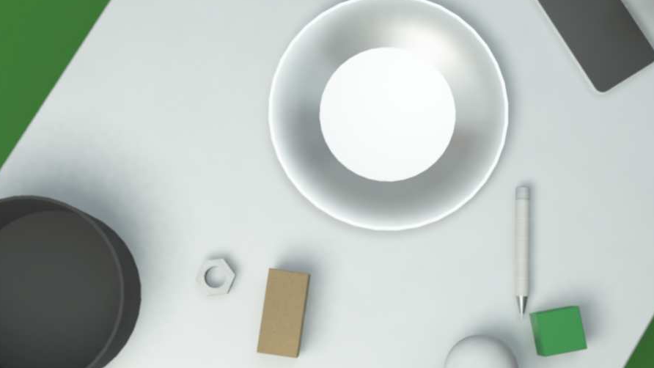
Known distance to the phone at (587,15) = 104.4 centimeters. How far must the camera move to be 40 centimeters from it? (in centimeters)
64.4 centimeters
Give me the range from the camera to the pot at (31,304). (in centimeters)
Approx. 102.5 centimeters
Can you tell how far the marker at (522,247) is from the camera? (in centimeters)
Approx. 101.5 centimeters
